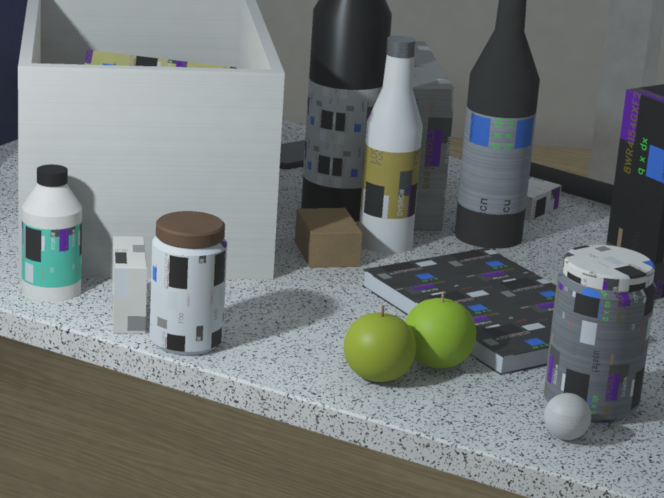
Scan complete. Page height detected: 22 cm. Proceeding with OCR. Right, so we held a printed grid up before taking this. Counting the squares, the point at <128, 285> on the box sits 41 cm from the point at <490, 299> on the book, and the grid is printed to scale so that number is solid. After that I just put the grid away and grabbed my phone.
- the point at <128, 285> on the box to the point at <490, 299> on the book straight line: 41 cm
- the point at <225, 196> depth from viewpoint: 195 cm
